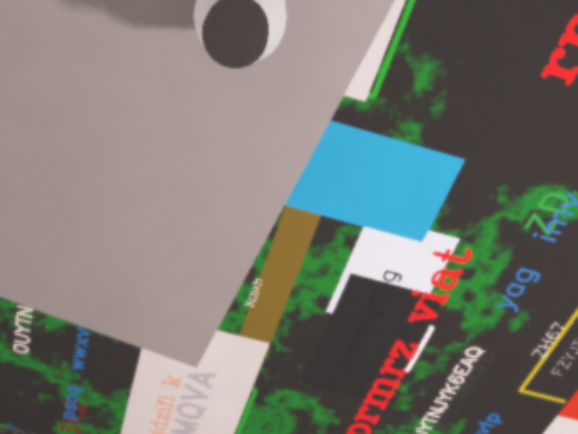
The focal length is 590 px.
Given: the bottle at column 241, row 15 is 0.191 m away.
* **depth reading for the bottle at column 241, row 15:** 0.191 m
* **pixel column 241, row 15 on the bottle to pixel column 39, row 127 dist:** 0.167 m
